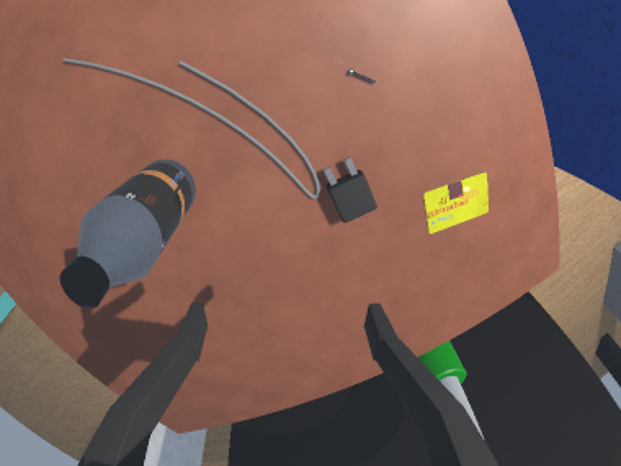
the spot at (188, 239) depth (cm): 31.8
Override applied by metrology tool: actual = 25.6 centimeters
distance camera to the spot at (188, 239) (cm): 25.6
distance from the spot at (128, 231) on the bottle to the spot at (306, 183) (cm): 14.4
